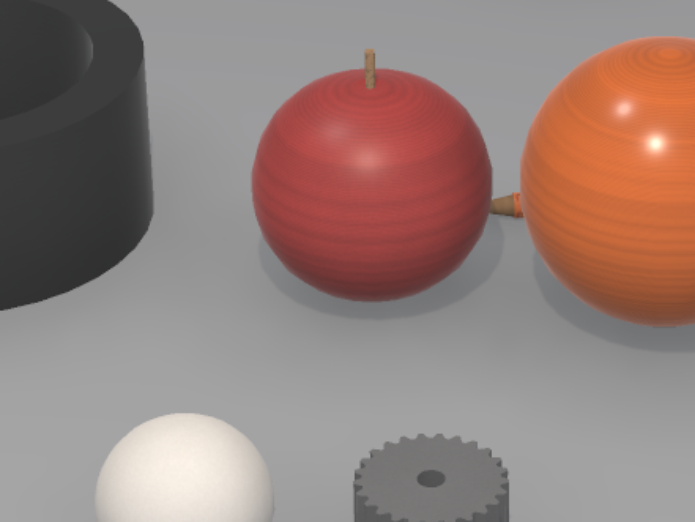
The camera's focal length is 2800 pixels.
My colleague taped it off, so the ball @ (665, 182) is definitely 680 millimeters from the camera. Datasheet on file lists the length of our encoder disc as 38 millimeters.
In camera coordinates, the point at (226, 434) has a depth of 626 millimeters.
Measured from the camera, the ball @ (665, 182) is 680 millimeters away.
